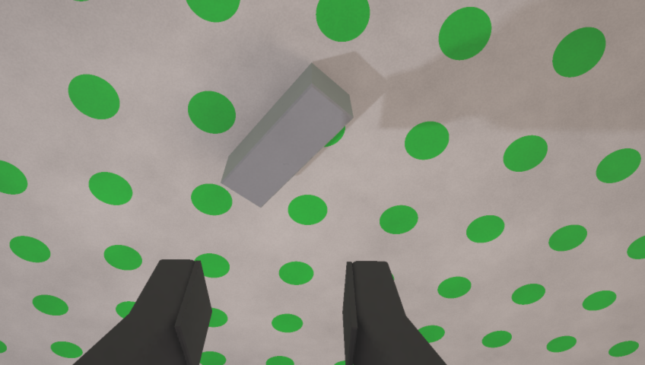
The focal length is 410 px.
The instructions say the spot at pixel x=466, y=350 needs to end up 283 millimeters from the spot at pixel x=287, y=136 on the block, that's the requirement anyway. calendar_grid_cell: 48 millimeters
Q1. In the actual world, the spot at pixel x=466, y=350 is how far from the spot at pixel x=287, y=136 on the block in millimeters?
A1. 217 millimeters.

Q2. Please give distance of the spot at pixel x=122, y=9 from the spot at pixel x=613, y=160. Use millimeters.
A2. 220 millimeters.

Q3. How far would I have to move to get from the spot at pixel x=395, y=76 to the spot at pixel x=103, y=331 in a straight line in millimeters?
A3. 238 millimeters.

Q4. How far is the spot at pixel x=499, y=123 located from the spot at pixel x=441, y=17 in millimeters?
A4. 56 millimeters.

